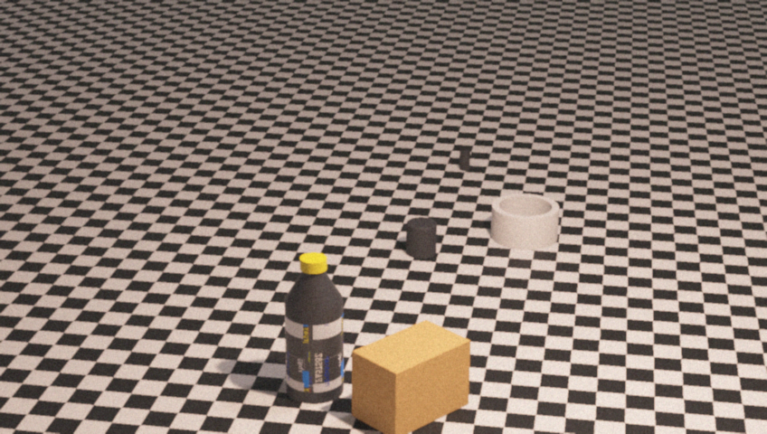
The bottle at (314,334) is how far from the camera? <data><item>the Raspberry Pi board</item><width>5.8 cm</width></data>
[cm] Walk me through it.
True span ≈ 6.5 cm
Endpoints: (285, 328), (343, 328)
Apparent span = 343 - 285 = 58 px
Focal length ≈ 1430 px
Distance from the camera = focal length · true span / apparent span = 1430 · 6.5 / 58 = 160.3 cm
